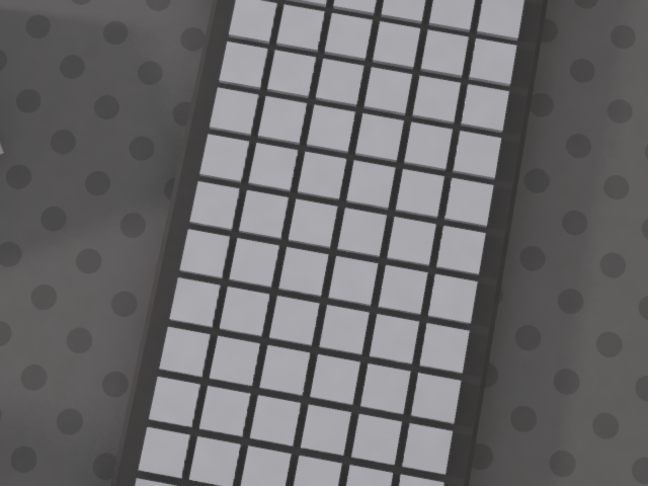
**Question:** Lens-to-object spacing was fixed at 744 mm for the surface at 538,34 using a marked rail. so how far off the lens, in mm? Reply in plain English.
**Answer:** 744 mm from the camera.

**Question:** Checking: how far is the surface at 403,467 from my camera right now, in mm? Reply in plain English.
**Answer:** It's 700 mm away.

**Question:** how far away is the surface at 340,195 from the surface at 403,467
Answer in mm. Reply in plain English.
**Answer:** Straight line: 130 mm.

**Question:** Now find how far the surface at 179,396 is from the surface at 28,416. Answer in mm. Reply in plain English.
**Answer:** I get 76 mm.

